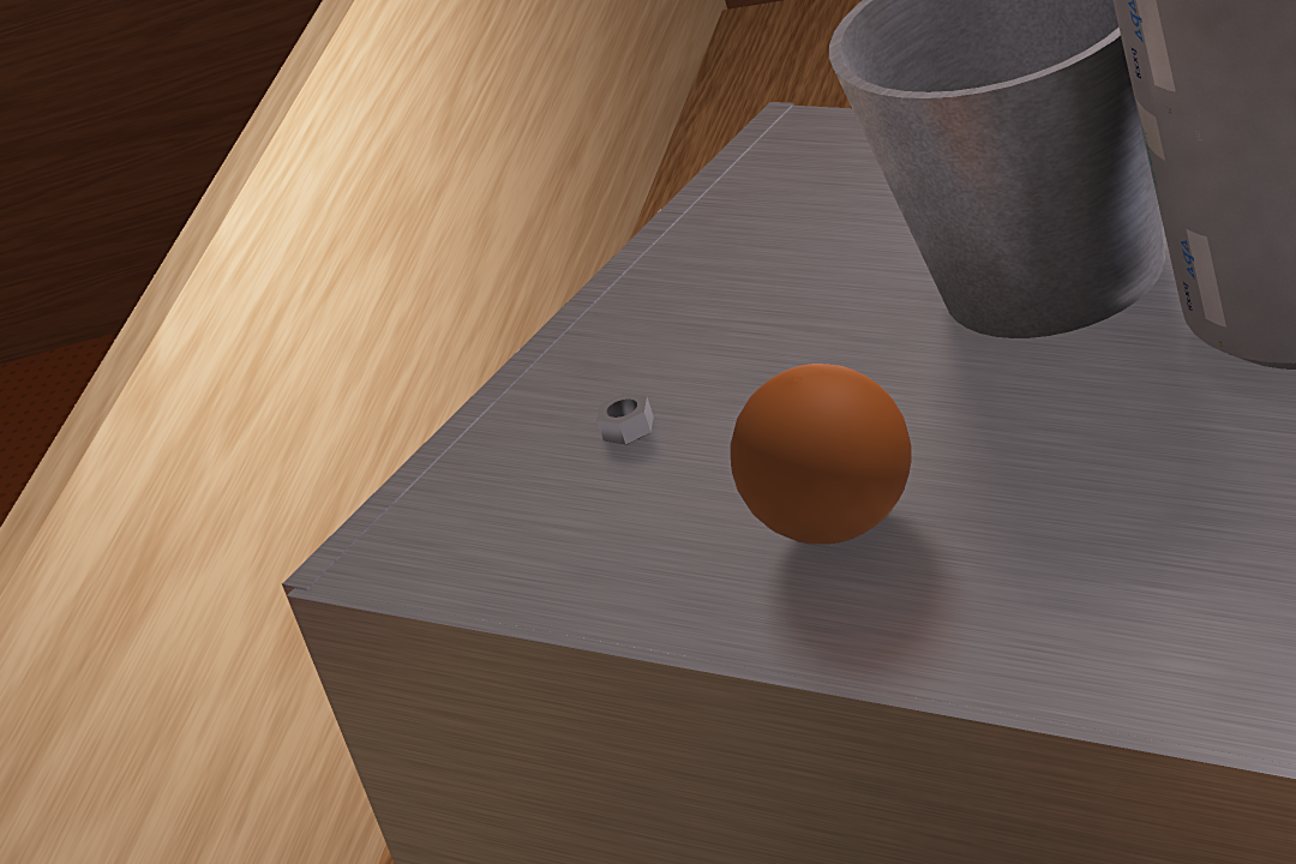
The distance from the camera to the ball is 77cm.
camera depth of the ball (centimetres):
77
